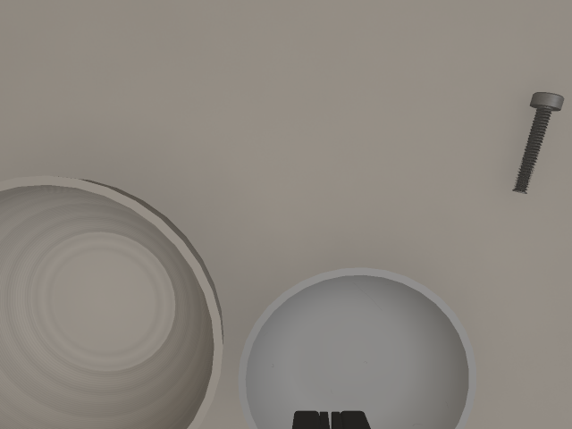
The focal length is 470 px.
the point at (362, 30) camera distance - 0.191 metres
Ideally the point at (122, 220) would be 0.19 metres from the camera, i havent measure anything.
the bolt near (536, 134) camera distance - 0.189 metres
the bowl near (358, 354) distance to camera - 0.206 metres
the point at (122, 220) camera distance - 0.191 metres
